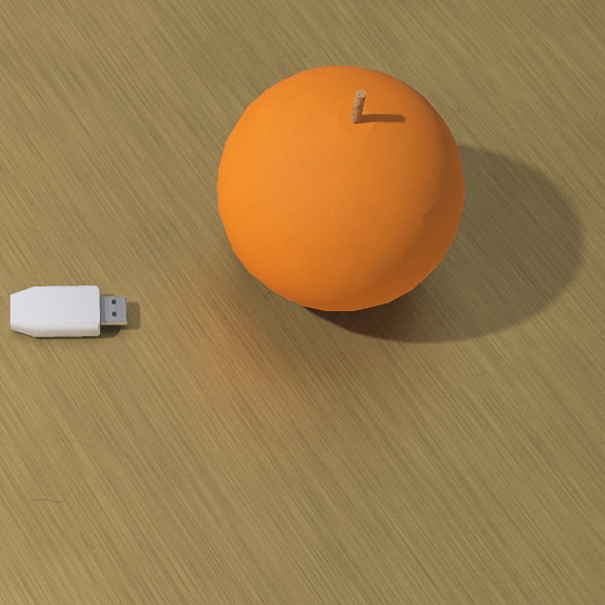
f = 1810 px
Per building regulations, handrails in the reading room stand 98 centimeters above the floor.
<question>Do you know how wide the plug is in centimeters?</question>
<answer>1.3 centimeters</answer>
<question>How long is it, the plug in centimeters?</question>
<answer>3 centimeters</answer>
